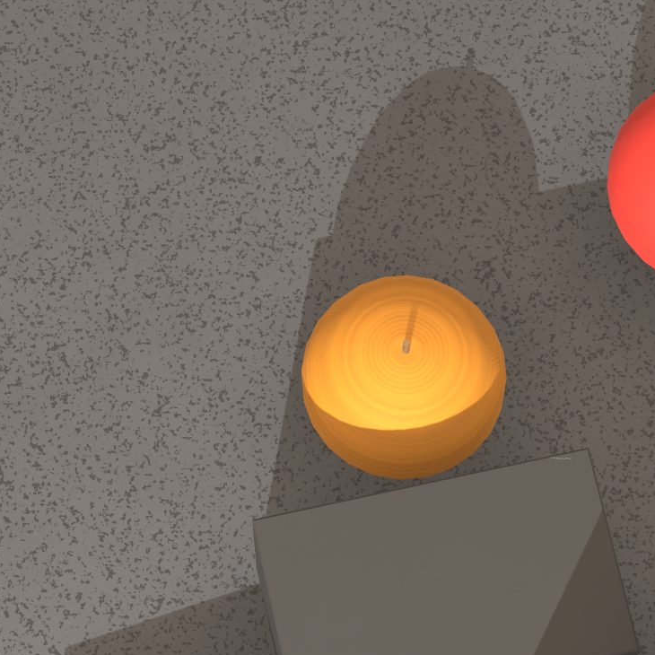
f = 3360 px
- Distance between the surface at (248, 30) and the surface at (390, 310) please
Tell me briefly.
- Just about 6.3 inches.
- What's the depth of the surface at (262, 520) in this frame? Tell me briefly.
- 46.2 inches, roughly.
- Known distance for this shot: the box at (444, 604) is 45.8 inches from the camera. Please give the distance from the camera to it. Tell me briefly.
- Using the given value, 45.8 inches.
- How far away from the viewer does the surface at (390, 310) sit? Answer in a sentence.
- The camera is 47.4 inches from the surface at (390, 310).
